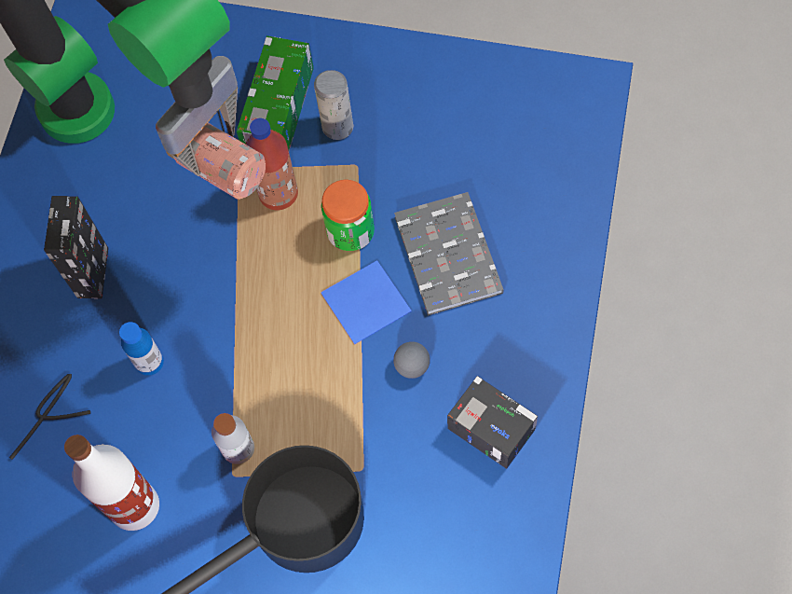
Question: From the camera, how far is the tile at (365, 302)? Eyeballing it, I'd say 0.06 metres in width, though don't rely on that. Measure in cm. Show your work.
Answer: Actual size ≈ 10.4 cm
Edges: (338, 318), (393, 286)
Size in the image = √((393 − 338)² + (318 − 286)²) = 64 px
Focal length ≈ 1240 px
Depth = focal length × actual size ÷ size in the image = 1240 × 10.4 ÷ 64 = 201.5 cm
